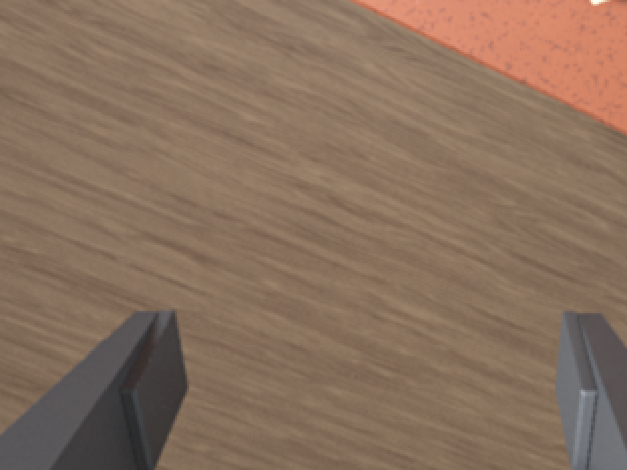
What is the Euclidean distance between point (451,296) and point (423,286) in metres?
0.05 m
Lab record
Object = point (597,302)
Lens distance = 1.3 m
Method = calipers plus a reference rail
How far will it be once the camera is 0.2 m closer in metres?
1.1 m
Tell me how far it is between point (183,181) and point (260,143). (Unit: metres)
0.15 m
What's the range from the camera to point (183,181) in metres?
1.31 m
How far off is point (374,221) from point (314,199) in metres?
0.11 m
